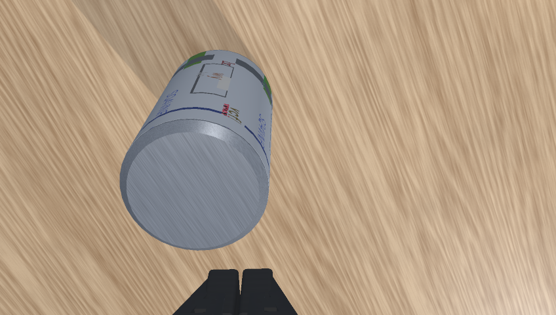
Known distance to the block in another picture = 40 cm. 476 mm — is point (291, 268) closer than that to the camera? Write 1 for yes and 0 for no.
1
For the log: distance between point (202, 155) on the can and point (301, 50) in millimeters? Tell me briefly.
131 mm or so.
